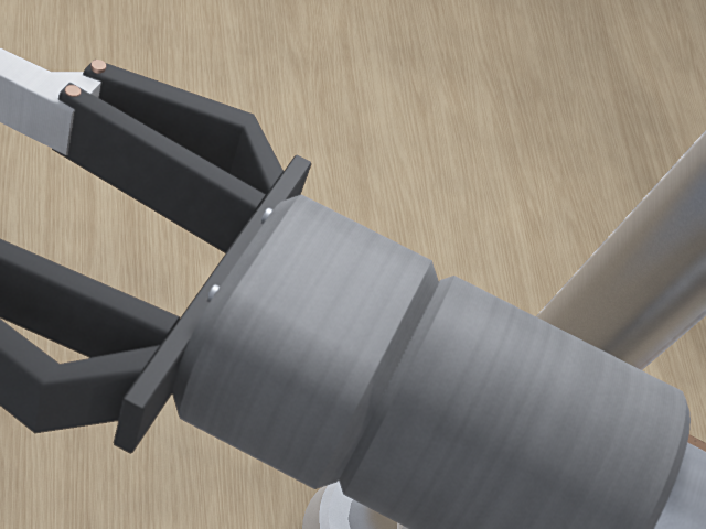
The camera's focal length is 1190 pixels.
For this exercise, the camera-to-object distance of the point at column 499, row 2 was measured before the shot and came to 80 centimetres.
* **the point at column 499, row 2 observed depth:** 80 centimetres
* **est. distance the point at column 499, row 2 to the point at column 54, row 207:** 35.8 centimetres
